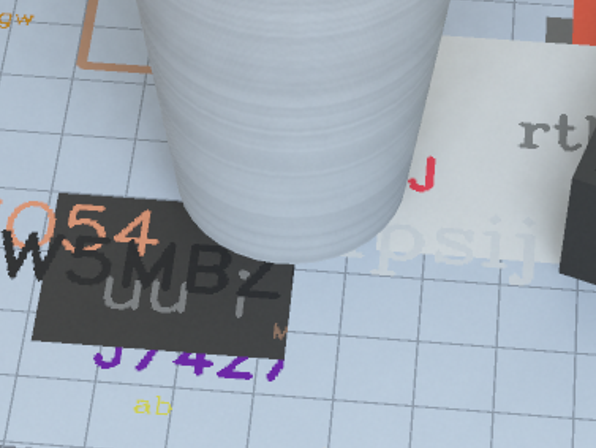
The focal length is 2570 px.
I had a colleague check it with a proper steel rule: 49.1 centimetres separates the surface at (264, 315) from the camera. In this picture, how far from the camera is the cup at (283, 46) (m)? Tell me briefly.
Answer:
Relative to the camera, the cup at (283, 46) sits at a depth of 0.439 m.
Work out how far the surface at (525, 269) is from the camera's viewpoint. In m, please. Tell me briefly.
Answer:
The distance between the lens and the surface at (525, 269) is 0.498 m.
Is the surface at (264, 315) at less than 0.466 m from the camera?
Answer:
no
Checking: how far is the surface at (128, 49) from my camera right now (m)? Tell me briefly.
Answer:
The distance between the lens and the surface at (128, 49) is 0.533 m.
